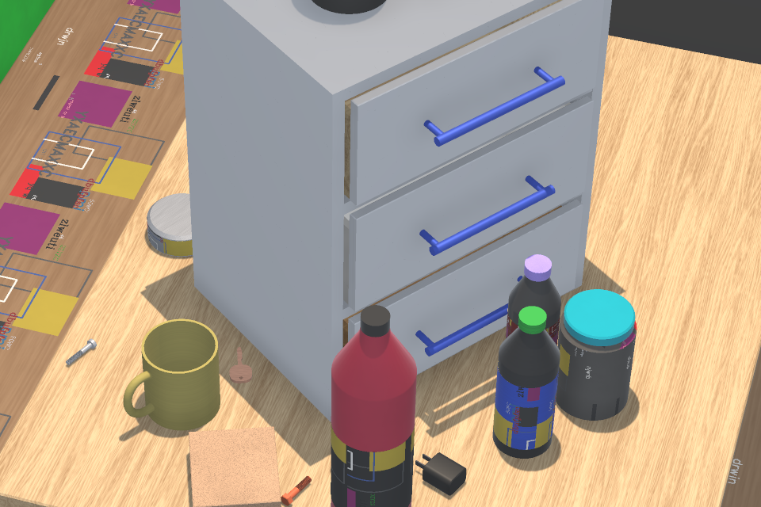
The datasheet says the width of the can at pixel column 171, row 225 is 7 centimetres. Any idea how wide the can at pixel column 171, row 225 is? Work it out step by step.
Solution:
Actual size ≈ 7.0 cm (from the question)
No estimate is needed, so the answer is 7.0 cm.
